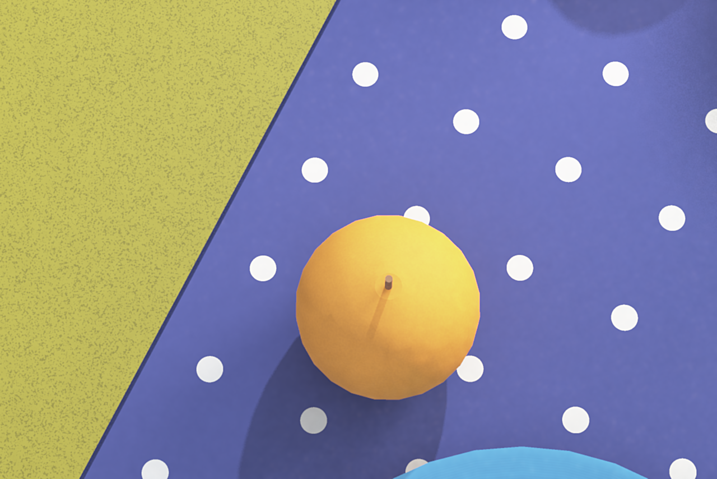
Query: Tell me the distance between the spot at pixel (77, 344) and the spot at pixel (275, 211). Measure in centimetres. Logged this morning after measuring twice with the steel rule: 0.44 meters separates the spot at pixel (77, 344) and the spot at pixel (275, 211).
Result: 44cm
